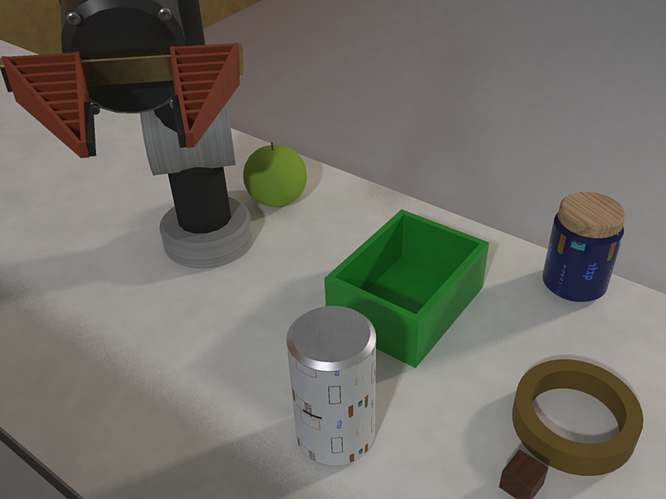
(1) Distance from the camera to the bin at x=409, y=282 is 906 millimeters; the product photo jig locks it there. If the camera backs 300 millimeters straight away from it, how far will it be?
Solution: Going by the figure you gave, it's 1206 millimeters.
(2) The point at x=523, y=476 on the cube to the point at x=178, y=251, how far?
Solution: It comes to 536 millimeters.
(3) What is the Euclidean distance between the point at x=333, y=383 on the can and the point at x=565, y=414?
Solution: 289 millimeters
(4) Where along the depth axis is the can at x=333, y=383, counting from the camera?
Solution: 609 millimeters from the camera.
